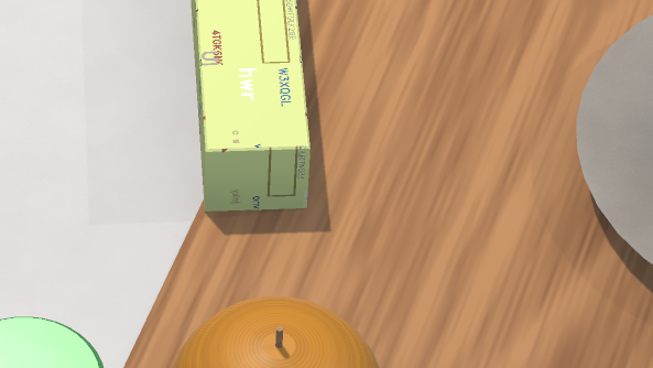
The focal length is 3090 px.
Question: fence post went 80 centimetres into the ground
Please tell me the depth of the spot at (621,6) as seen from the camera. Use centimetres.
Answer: 132.6 centimetres.

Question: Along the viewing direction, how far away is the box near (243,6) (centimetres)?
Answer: 126.5 centimetres.

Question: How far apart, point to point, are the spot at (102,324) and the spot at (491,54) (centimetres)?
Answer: 21.5 centimetres.

